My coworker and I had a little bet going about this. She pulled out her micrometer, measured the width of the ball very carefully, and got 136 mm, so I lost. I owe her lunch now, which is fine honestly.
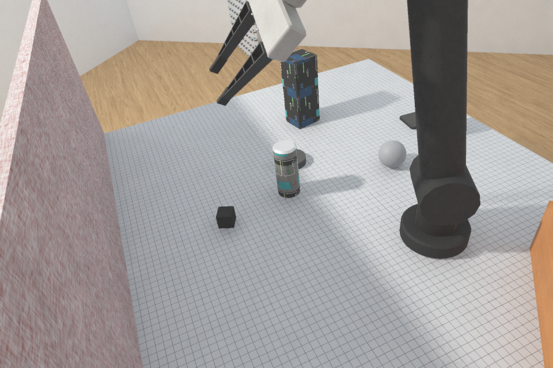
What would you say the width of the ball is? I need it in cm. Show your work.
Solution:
Actual size ≈ 13.6 cm (your figure)
There's nothing to calculate: the width is 13.6 cm.
